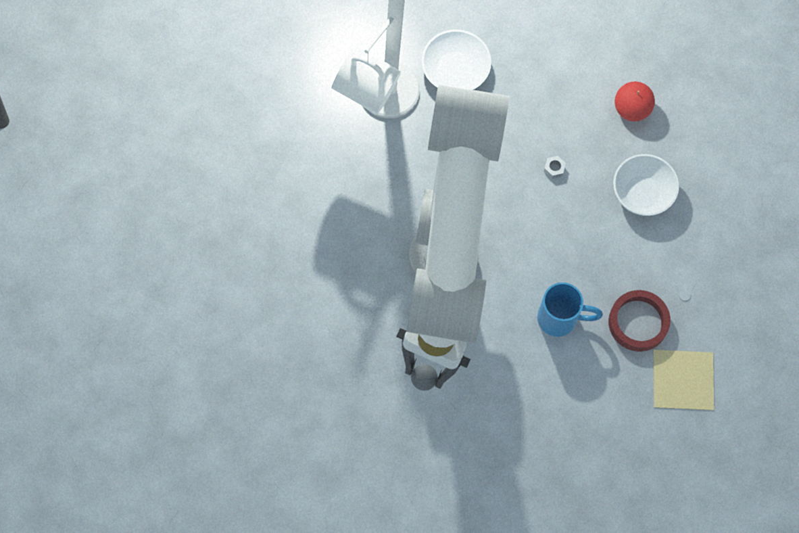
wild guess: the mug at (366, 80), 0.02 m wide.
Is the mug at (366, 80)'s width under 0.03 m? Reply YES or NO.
NO

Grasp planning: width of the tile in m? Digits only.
0.1

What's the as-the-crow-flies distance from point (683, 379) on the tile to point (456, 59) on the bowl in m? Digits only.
0.67

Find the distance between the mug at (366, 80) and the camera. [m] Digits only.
3.07

